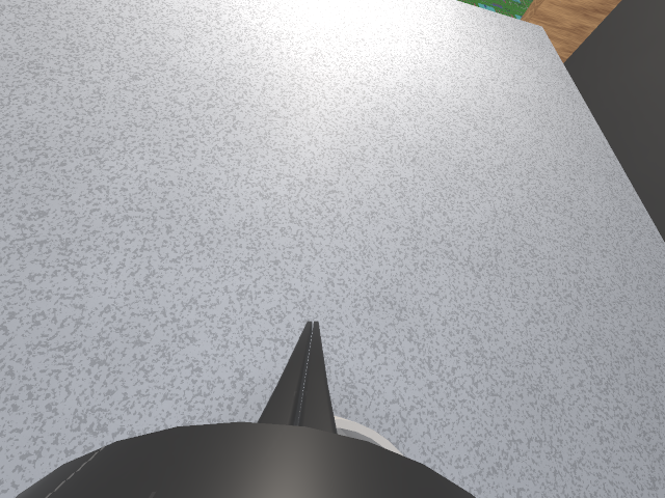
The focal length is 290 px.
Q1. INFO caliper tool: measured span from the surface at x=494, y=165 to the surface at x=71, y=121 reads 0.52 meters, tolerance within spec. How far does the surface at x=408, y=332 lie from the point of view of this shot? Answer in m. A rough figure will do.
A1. 0.28 meters

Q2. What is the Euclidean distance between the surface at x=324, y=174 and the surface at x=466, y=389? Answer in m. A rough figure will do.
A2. 0.27 meters

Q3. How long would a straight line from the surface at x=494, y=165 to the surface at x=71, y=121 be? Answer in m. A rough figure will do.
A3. 0.52 meters

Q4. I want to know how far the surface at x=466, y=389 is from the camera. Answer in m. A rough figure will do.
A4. 0.27 meters

